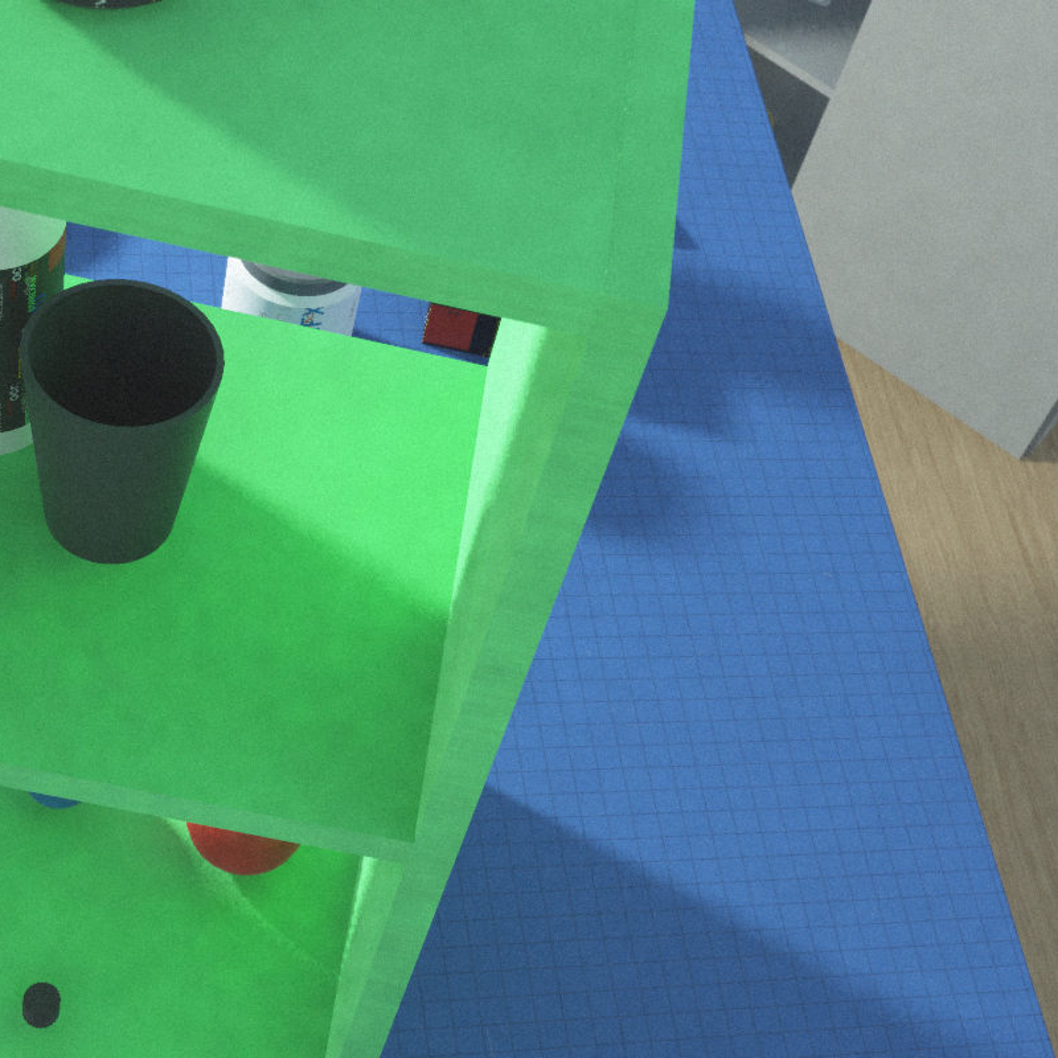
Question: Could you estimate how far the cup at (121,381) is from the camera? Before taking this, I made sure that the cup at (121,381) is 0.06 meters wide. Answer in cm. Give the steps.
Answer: Physical span ≈ 6.0 cm, as given
Endpoints: (31, 433), (212, 406)
Span in the image = √((212 - 31)² + (433 - 406)²) = 183 px
Focal length ≈ 2130 px
Depth = focal length · physical span / span in the image = 2130 · 6.0 / 183 = 69.8 cm
